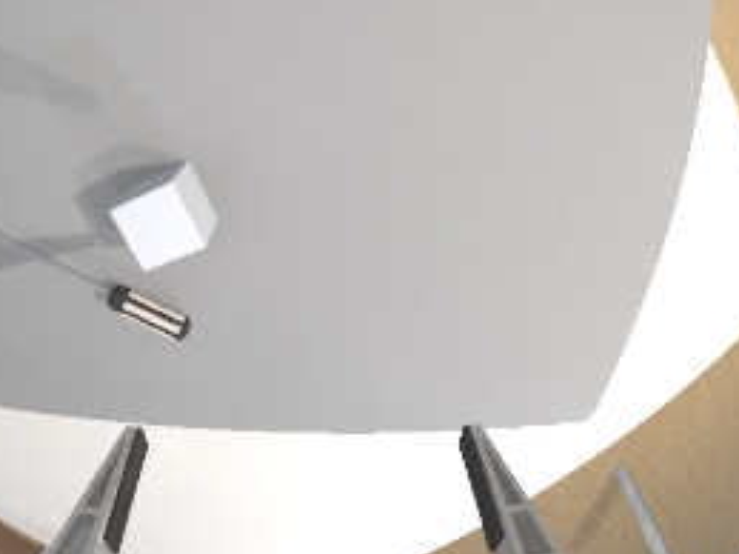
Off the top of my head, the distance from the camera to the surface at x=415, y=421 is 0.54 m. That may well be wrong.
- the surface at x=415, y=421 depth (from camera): 0.316 m
